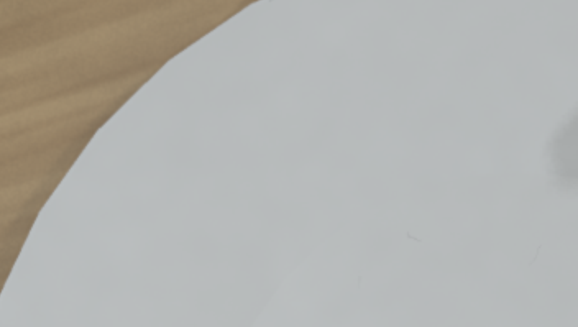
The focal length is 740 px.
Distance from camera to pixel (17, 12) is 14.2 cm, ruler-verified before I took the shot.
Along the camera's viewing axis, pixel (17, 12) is 14.2 cm out.
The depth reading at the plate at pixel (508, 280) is 13.7 cm.
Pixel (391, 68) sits 13.1 cm from the camera.
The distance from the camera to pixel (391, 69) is 13.1 cm.
